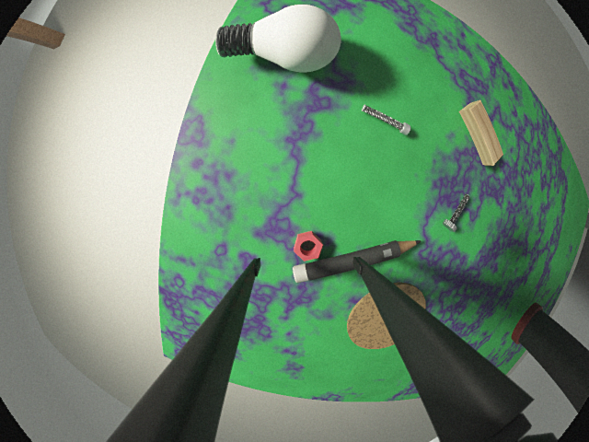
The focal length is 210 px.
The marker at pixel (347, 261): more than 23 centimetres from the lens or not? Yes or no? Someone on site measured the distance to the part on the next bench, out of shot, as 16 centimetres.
no

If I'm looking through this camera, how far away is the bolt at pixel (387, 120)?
14 centimetres

